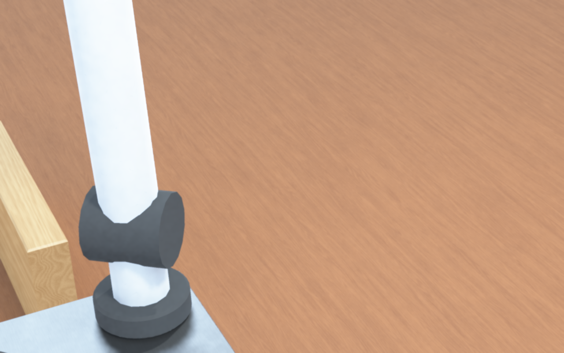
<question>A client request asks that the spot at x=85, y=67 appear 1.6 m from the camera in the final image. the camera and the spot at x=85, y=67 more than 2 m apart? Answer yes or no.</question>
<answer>no</answer>
